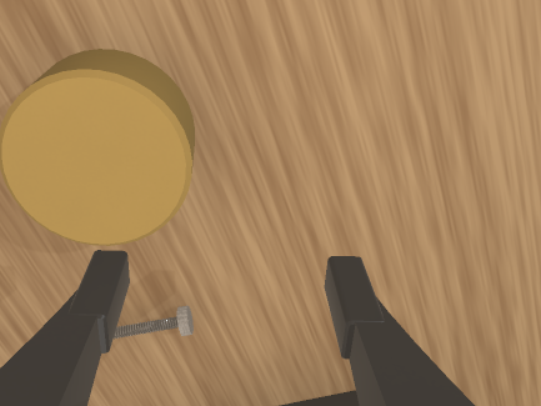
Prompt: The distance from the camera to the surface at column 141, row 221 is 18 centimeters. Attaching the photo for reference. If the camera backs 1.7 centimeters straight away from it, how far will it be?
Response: 19.7 centimeters

